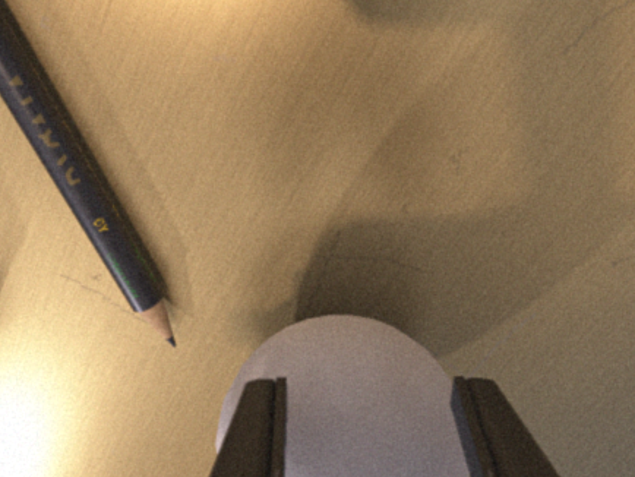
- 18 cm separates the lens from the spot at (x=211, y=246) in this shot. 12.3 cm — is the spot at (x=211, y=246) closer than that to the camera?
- no
